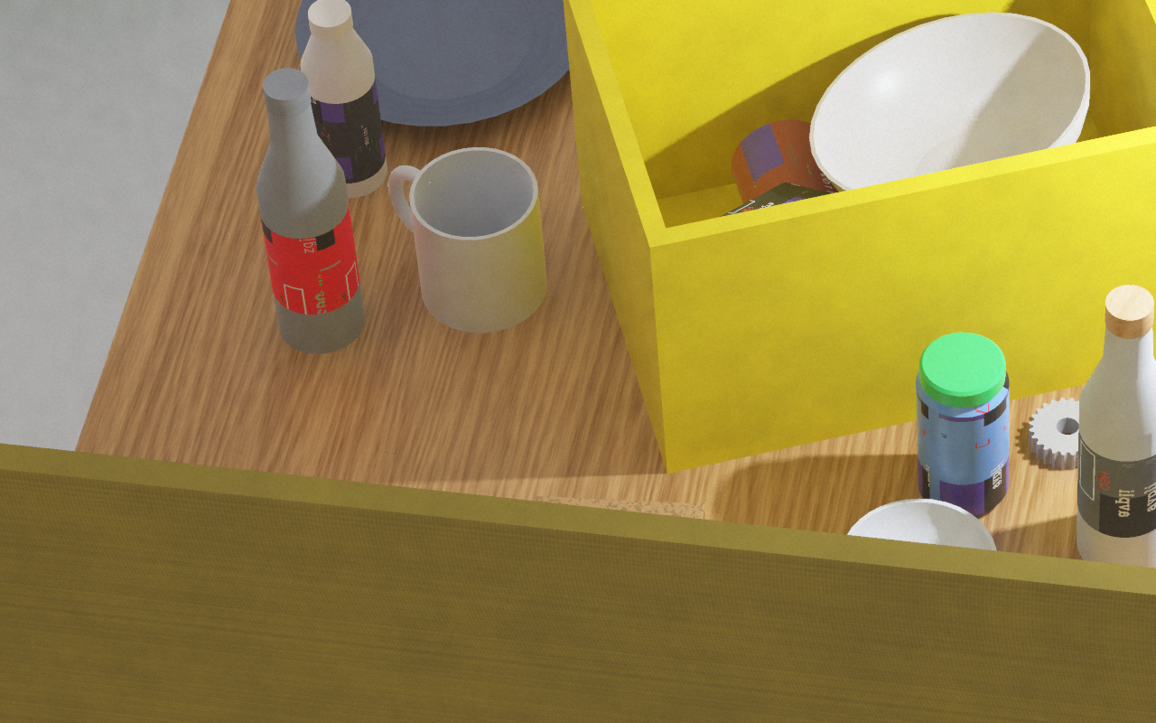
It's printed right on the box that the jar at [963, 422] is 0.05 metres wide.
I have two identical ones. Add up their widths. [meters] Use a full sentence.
It works out to 0.1 metres.
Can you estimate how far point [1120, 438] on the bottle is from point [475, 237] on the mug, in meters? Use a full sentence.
Between point [475, 237] on the mug and point [1120, 438] on the bottle, the distance is 0.41 metres.
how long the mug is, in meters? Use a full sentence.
The span of the mug along its longest direction is 0.11 metres.
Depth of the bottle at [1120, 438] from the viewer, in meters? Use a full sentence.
The distance between the lens and the bottle at [1120, 438] is 2.6 metres.
